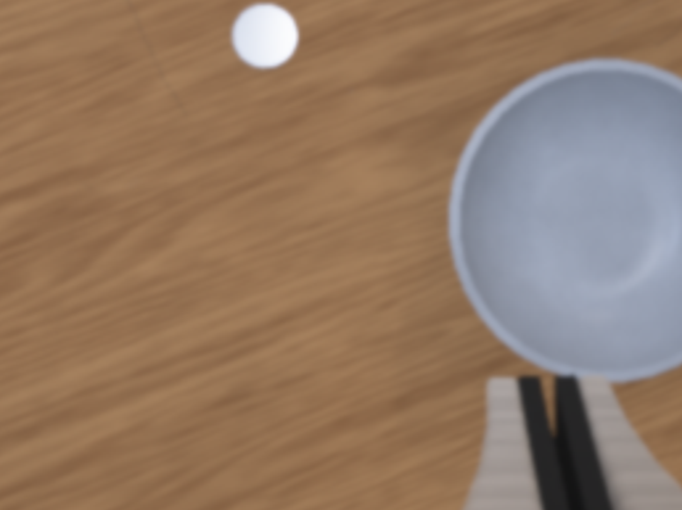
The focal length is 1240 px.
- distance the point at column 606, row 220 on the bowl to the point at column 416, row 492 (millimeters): 105
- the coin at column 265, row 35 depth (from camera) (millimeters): 387
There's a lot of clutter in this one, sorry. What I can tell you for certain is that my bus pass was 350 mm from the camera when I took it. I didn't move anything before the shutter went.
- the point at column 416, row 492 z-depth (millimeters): 399
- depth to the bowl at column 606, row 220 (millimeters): 393
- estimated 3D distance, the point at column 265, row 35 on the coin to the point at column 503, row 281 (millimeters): 107
